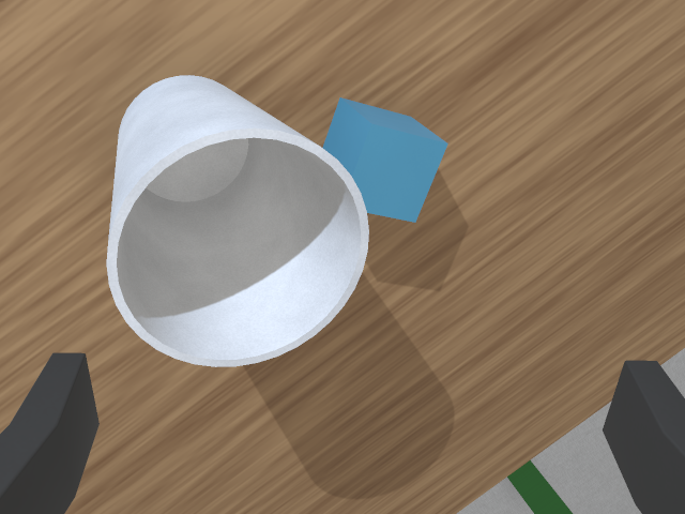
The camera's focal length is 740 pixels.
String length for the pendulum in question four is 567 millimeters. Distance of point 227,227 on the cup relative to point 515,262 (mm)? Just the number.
188
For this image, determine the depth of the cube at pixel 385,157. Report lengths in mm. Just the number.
325
